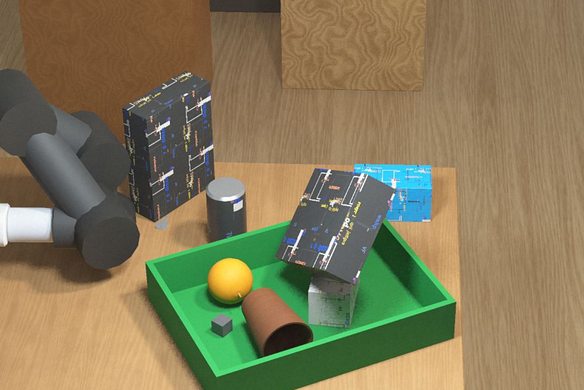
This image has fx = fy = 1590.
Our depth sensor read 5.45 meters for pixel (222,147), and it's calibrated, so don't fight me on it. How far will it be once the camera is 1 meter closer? It works out to 4.45 meters.
